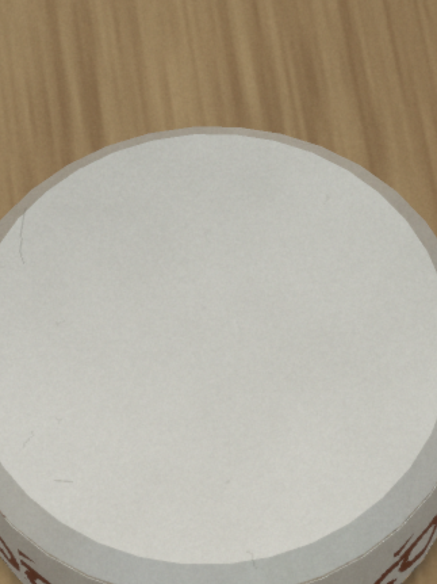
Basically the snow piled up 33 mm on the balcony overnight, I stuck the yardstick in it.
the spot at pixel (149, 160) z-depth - 430 mm.
